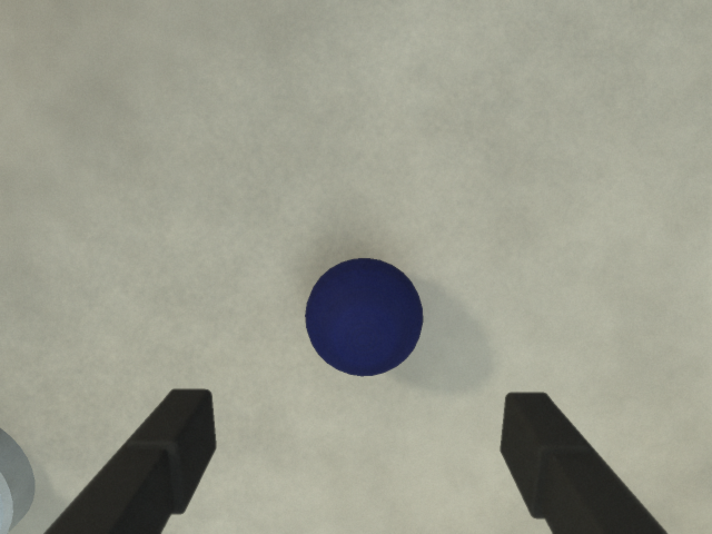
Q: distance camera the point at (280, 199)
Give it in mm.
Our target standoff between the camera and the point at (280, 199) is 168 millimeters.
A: 219
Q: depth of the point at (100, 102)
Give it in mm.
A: 209
